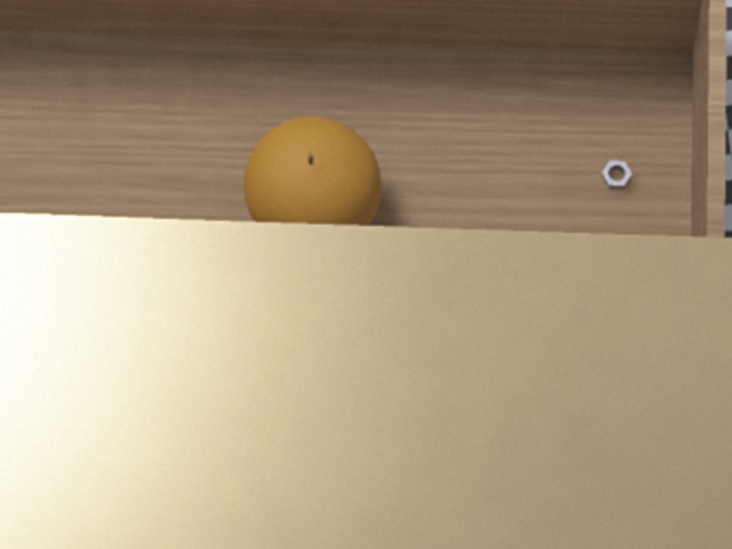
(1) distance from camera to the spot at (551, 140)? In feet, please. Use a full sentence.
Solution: The spot at (551, 140) sits 6.3 ft from the camera.
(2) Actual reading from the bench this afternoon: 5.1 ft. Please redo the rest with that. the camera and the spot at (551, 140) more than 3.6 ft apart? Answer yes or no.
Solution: yes
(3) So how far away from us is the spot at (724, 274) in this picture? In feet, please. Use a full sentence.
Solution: The distance between the lens and the spot at (724, 274) is 4.6 ft.
